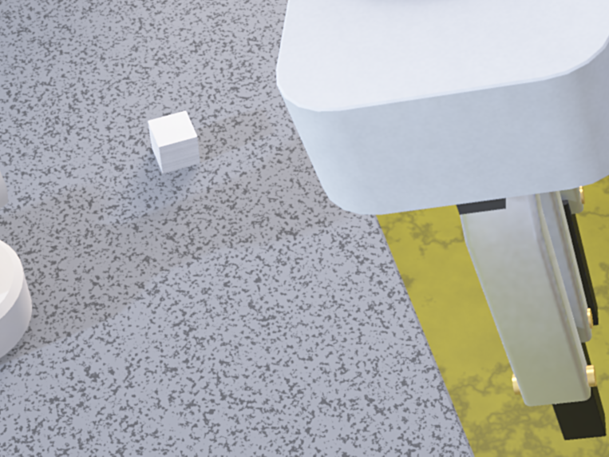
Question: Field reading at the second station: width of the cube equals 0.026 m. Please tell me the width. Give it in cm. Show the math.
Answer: Real size = 2.6 cm (as stated)
No estimate is needed, so the answer is 2.6 cm.
